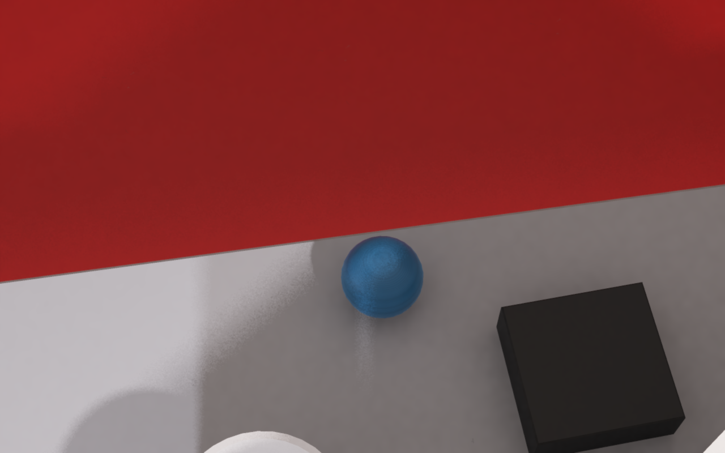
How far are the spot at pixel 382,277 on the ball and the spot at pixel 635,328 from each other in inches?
about 4.8 in
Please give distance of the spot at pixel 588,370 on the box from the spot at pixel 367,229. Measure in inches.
about 30.1 in
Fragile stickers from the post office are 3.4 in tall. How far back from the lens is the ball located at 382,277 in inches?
about 22.8 in
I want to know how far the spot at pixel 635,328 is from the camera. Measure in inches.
about 22.8 in
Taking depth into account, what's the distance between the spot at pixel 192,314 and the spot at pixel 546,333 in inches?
about 6.8 in
